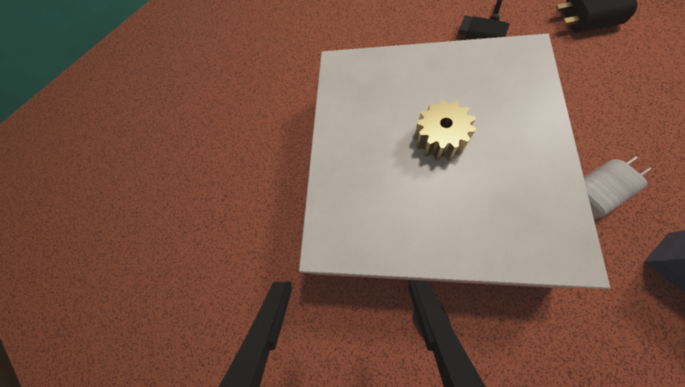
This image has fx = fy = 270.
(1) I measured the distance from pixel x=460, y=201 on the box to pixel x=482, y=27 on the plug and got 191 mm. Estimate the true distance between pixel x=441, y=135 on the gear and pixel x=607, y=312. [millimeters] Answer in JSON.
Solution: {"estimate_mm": 161}
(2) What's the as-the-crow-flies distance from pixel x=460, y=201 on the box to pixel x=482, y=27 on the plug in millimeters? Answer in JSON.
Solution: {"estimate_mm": 191}
